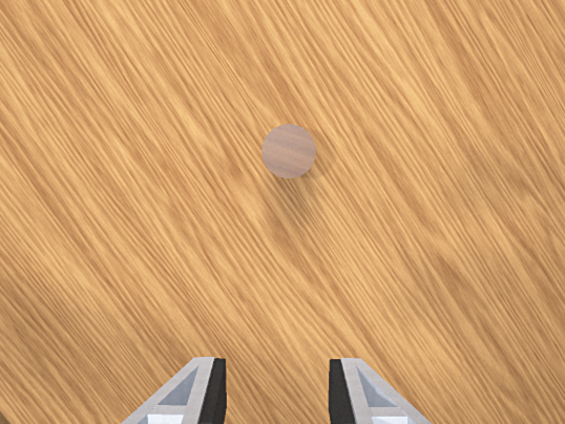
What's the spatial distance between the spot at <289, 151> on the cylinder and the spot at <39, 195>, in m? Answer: 0.231
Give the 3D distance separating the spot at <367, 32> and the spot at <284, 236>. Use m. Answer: 0.183
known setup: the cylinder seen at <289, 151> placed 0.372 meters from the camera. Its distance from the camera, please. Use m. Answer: 0.372
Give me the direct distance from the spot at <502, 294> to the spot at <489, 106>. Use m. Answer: 0.173
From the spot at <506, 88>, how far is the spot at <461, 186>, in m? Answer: 0.092
